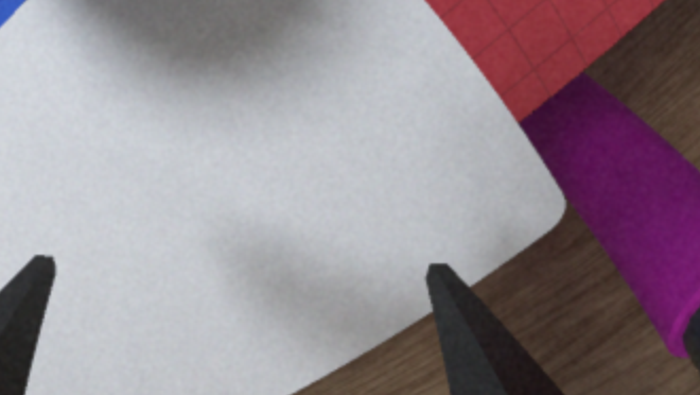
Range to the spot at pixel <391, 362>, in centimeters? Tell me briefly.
Depth: 59.5 cm.
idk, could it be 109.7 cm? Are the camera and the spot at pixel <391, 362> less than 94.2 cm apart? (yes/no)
yes
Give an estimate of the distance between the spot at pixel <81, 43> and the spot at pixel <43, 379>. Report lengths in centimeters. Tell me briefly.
Straight line: 19.5 cm.
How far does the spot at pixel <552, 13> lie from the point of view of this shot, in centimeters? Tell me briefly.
16.1 cm or so.
